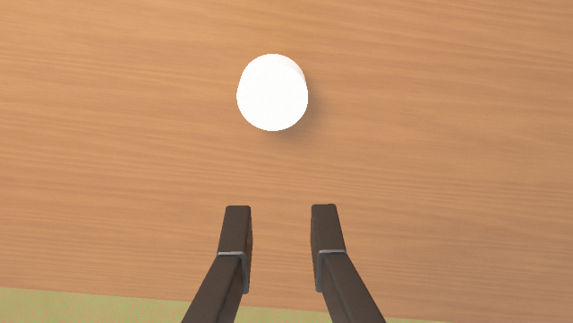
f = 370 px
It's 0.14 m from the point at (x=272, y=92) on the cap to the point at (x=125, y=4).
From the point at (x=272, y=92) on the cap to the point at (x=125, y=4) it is 0.14 m.
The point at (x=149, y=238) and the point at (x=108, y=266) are 0.071 m apart.
